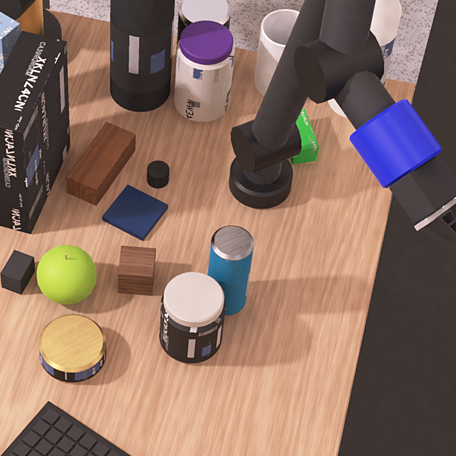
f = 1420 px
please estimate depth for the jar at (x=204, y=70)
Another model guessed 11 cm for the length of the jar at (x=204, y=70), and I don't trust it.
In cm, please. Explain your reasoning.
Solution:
Actual size ≈ 14.8 cm
Opposite edges: (201, 121), (207, 20)
Apparent size = √((207 − 201)² + (121 − 20)²) = 101 px
Depth = focal length × actual size ÷ apparent size = 1420 × 14.8 ÷ 101 = 208.1 cm
